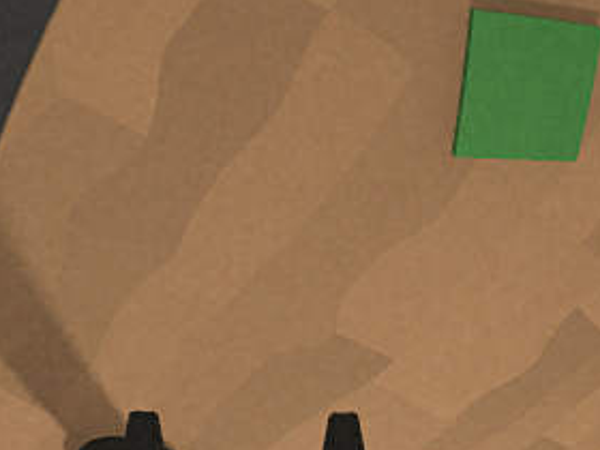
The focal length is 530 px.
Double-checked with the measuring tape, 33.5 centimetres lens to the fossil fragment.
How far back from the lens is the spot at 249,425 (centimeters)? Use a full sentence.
The distance between the lens and the spot at 249,425 is 33.3 centimetres.

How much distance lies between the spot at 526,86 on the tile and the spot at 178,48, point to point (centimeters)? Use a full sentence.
The vector from the spot at 526,86 on the tile to the spot at 178,48 has a length of 15.3 centimetres.

